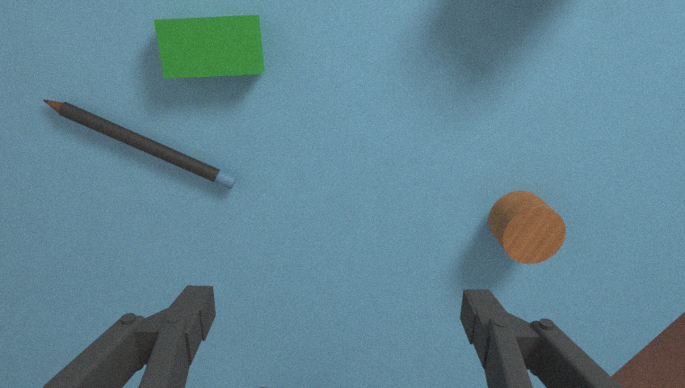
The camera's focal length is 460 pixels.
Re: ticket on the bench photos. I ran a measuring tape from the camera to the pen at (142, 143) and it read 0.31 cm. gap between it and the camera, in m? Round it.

About 0.31 meters, going by the photo. Is 0.31 cm a typo?

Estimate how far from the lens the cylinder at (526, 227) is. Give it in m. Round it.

0.31 meters

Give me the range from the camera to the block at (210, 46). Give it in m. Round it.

0.28 meters

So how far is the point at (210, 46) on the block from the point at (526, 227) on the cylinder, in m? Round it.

0.23 meters

